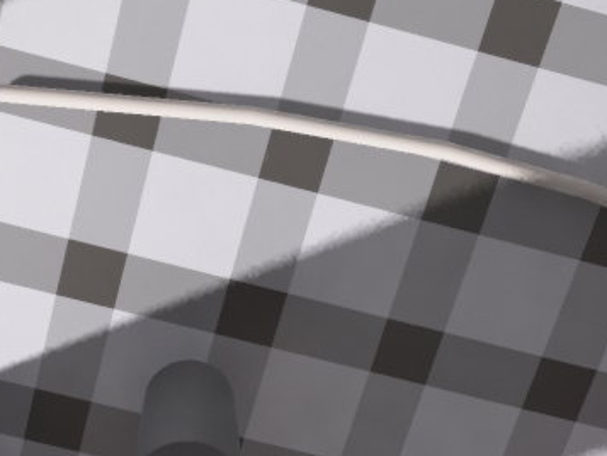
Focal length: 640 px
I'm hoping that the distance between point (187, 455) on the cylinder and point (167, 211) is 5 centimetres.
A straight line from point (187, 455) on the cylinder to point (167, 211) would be 6 centimetres long.
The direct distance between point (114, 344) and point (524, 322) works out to 10 centimetres.
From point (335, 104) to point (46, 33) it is 7 centimetres.
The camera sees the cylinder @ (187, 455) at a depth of 13 centimetres.
